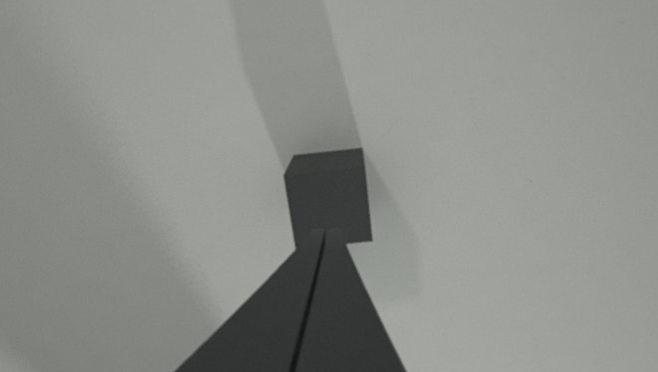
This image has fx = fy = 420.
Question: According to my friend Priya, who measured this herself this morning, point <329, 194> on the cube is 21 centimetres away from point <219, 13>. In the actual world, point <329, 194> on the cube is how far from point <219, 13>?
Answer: 21 centimetres

